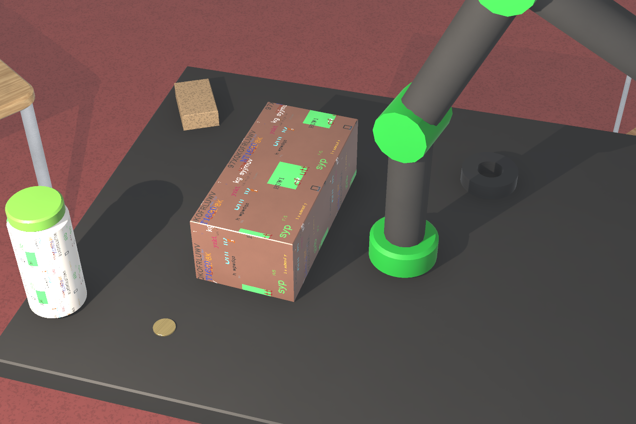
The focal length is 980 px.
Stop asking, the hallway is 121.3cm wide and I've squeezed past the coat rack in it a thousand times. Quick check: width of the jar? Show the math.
Distance from the camera ~ 98.9 cm
Endpoints: (16, 260), (75, 243)
Apparent size = sqrt((75 - 16)**2 + (260 - 243)**2) = 61 px
Real size = distance from the camera * apparent size / focal length = 98.9 * 61 / 980 = 6.2 cm
